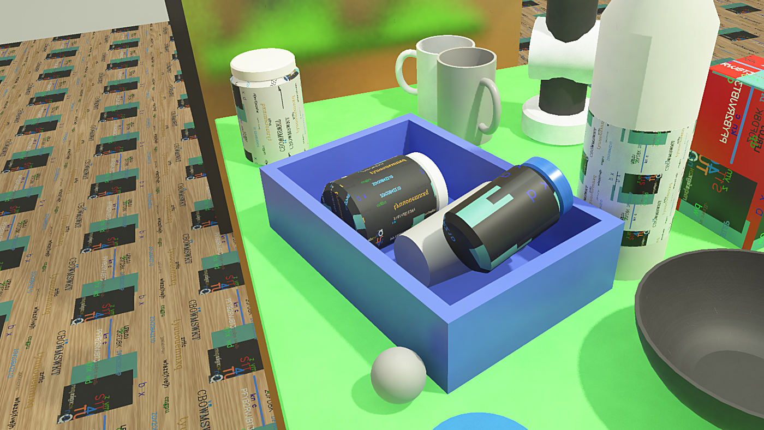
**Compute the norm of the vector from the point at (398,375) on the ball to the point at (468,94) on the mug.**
about 43.3 cm

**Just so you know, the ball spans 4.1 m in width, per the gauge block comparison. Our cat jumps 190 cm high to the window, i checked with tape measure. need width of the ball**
Roughly 4.1 cm. The 4.1 m figure must have the wrong number or unit.

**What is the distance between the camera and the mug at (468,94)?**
about 79.5 cm

